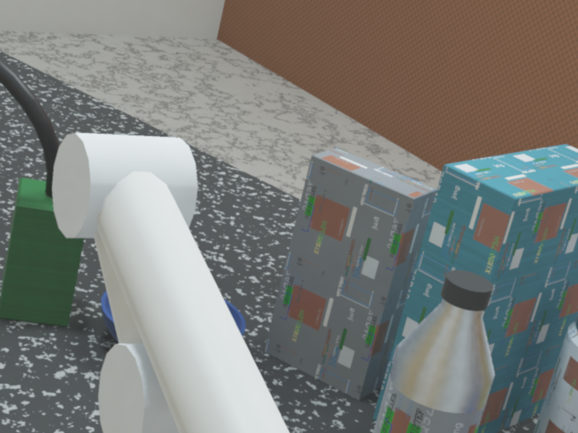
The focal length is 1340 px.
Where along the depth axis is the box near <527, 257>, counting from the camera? 38 inches
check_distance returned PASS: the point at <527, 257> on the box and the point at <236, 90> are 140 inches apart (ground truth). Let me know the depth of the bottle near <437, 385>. 31.2 inches
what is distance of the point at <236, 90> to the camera 175.1 inches
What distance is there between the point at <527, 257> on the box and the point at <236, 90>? 140 inches
